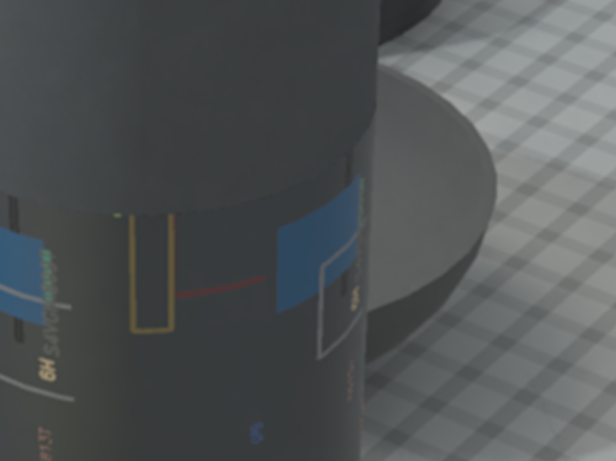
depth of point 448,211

71 centimeters

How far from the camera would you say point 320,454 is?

52.3 centimeters

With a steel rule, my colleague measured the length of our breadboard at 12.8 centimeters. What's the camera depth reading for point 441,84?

81.8 centimeters

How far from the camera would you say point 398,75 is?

73 centimeters

